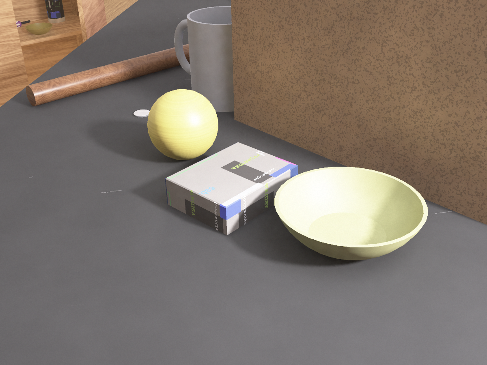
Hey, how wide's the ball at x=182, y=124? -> That'd be about 65 mm.
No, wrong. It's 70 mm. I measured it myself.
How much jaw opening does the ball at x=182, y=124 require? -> 70 mm
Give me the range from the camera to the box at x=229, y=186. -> Depth: 506 mm.
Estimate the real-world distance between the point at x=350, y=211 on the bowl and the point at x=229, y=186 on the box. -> It comes to 108 mm.
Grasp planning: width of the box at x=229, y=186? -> 106 mm wide.
